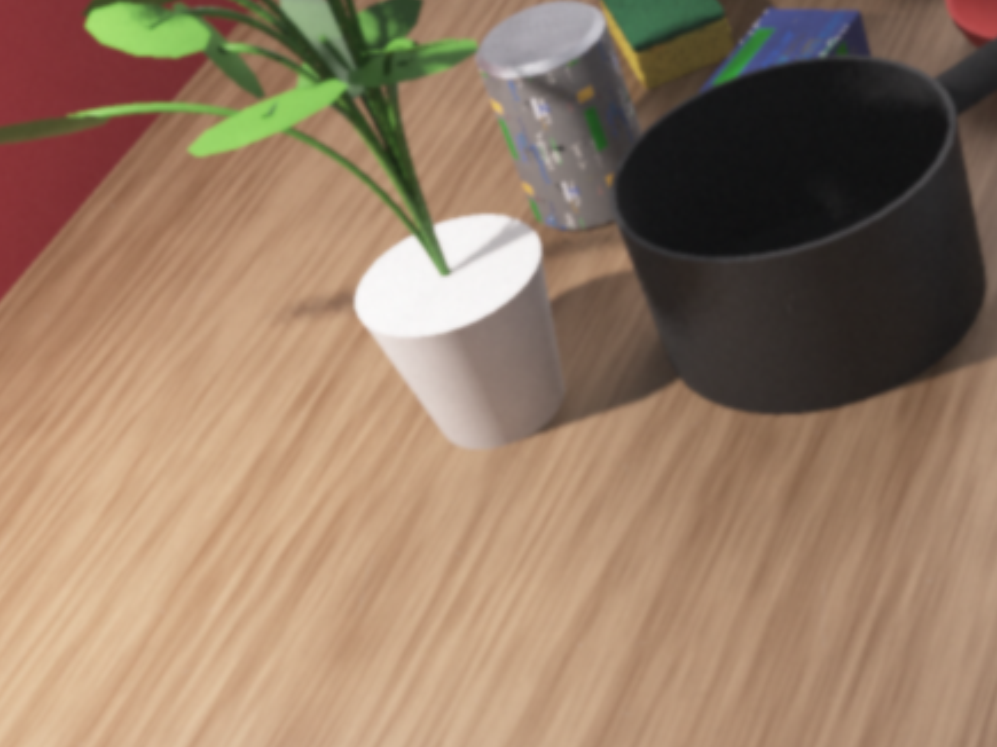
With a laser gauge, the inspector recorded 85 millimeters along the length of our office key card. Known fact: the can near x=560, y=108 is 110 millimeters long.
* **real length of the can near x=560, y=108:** 110 millimeters.
